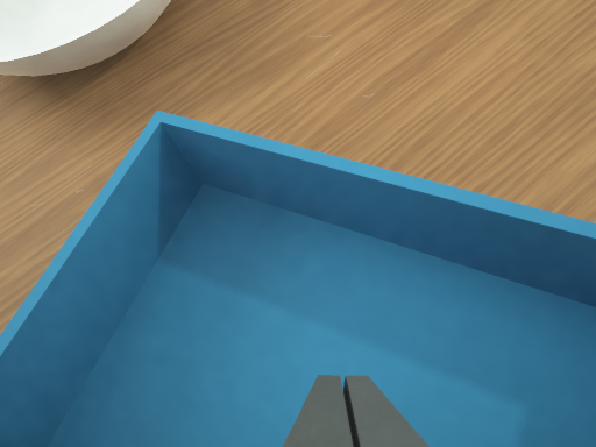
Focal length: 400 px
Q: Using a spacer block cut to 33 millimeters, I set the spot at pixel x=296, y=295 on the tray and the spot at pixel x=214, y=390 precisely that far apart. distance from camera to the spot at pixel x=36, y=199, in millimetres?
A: roughly 150 millimeters
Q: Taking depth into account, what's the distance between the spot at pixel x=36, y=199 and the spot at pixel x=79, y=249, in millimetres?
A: roughly 70 millimeters
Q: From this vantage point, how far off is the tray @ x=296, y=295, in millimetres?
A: roughly 115 millimeters
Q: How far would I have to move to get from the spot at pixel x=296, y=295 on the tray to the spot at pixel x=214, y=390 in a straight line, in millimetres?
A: 33 millimeters
